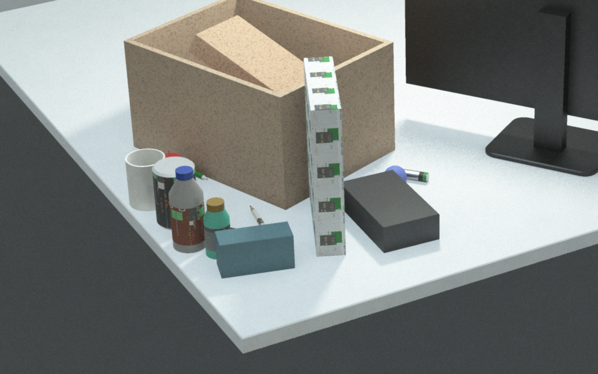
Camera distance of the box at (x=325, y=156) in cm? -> 278 centimetres
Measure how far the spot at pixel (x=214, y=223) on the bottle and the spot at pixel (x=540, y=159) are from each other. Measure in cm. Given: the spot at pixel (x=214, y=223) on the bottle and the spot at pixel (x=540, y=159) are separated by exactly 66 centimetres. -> 66 centimetres
